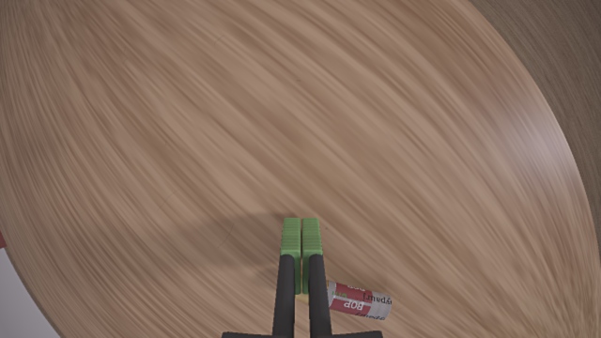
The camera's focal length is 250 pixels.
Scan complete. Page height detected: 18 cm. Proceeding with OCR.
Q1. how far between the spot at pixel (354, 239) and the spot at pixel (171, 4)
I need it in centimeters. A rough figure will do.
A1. 16

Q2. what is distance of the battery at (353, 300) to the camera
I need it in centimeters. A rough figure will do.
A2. 10

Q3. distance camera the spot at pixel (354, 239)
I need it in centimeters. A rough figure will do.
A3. 11

